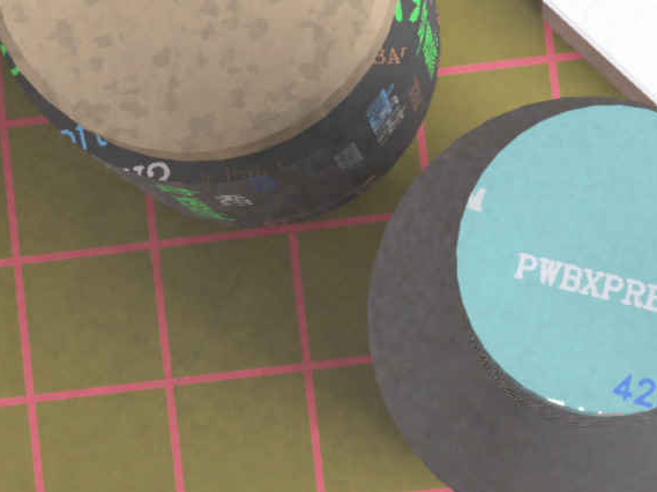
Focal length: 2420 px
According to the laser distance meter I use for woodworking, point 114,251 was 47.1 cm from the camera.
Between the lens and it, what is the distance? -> From what you told me, 47.1 cm.
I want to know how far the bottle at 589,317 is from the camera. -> Depth: 23.2 cm.
